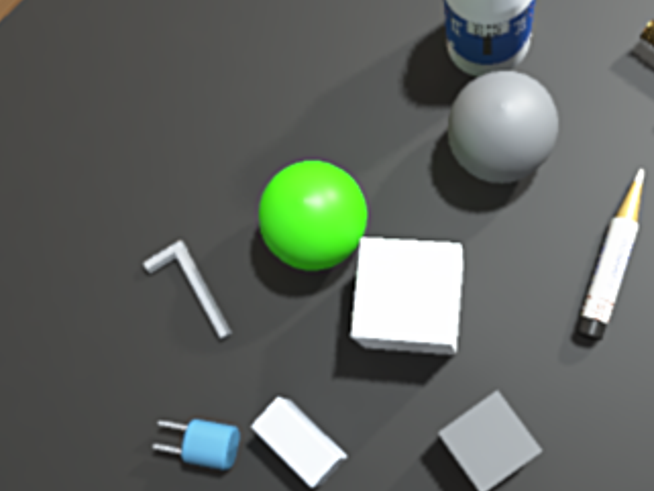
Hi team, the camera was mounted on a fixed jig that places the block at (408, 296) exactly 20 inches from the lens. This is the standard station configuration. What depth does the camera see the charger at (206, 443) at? The distance from the camera to the charger at (206, 443) is 21.6 inches.
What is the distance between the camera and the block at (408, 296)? The z-distance from the camera to the block at (408, 296) is 20 inches.
